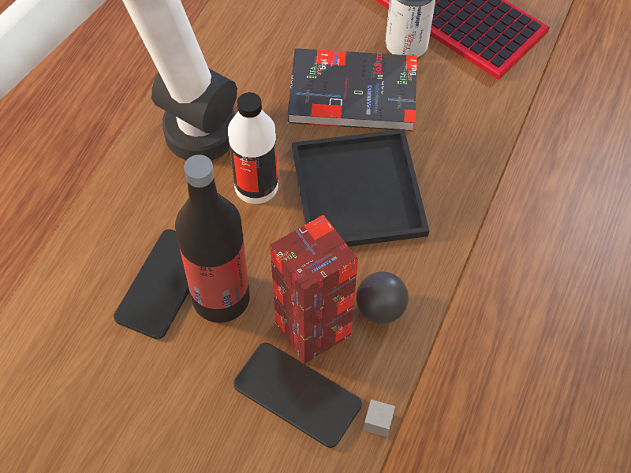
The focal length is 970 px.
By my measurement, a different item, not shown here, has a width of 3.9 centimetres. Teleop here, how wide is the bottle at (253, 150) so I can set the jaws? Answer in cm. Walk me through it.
Distance from the camera ≈ 125.0 cm
Edge pixels: (230, 150), (276, 146)
Span in pixels = √((276 - 230)² + (150 - 146)²) = 46 px
Real span = distance from the camera · span in pixels / focal length = 125.0 · 46 / 970 = 5.9 cm
